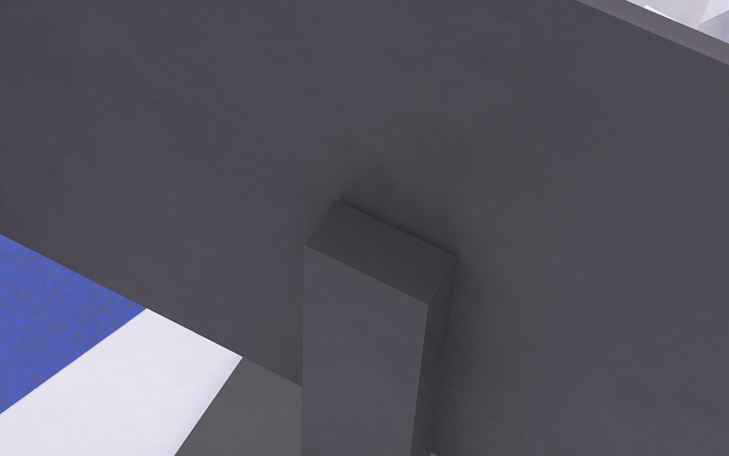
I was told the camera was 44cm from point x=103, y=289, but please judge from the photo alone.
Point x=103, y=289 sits 192.6cm from the camera.
